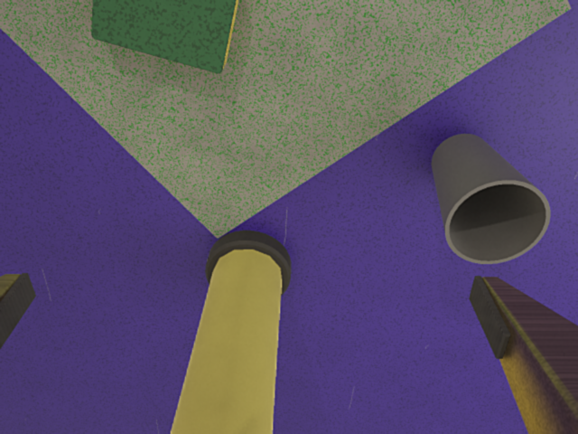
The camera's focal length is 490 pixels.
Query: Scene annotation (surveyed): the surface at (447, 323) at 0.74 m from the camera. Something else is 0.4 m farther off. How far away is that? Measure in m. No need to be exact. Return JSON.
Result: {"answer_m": 1.14}
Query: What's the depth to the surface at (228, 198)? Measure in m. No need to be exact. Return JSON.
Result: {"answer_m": 0.63}
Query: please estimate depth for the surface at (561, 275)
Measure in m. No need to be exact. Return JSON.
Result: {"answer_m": 0.68}
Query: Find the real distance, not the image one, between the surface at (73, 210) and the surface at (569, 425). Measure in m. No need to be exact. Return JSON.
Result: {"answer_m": 0.65}
